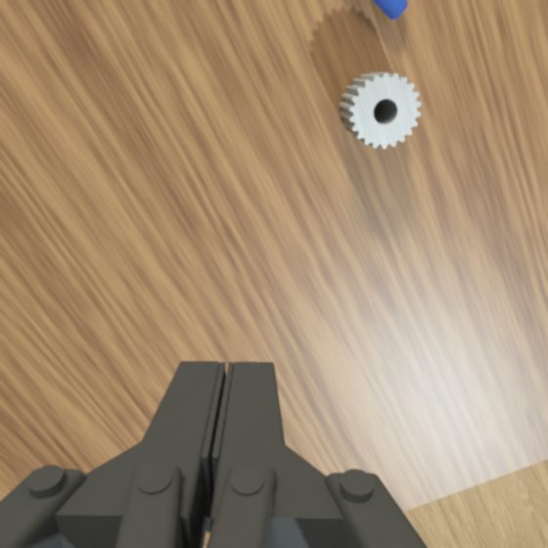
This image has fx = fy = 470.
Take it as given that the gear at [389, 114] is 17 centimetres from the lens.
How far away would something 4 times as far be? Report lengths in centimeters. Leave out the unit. 68
